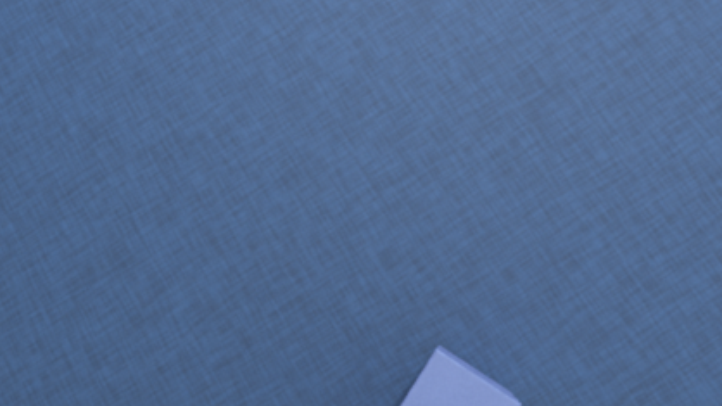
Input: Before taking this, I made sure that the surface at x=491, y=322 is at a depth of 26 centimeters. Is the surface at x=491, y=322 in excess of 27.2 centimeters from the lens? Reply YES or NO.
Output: NO.
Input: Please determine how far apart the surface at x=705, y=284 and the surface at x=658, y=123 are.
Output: Approx. 5.7 centimeters.
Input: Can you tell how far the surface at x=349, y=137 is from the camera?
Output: Approx. 27.7 centimeters.
